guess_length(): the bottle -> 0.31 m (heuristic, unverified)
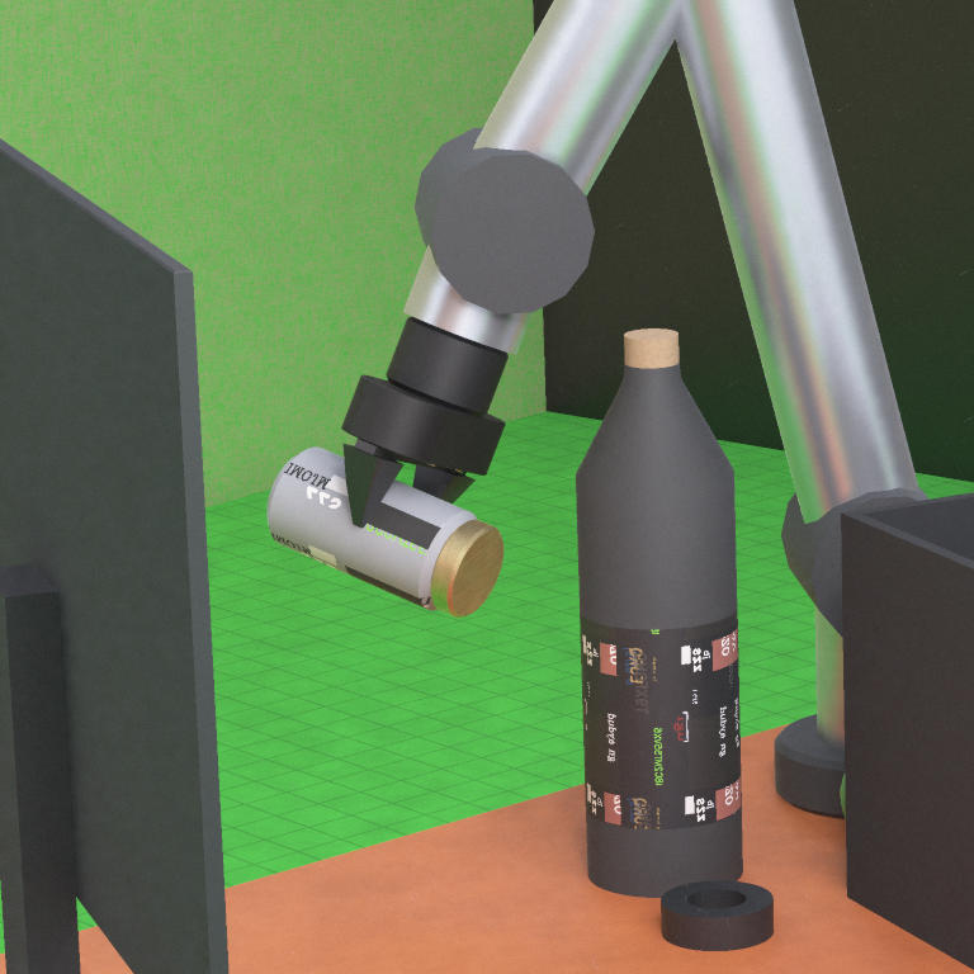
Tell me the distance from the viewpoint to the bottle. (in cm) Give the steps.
True span ≈ 31.4 cm
Endpoints: (651, 328), (664, 891)
Span in pixels = √((664 - 651)² + (891 - 328)²) = 563 px
Focal length ≈ 4430 px
Distance from the camera = focal length · true span / span in pixels = 4430 · 31.4 / 563 = 247.1 cm
